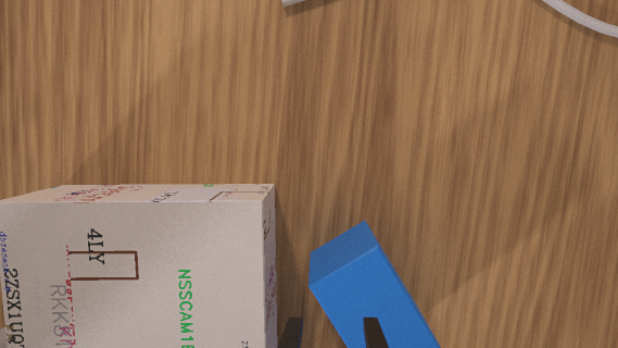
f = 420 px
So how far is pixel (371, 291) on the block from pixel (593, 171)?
186 mm
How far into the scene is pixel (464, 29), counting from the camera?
279 mm
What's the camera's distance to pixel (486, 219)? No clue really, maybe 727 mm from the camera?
294 mm
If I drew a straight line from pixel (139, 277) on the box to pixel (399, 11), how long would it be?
230 mm
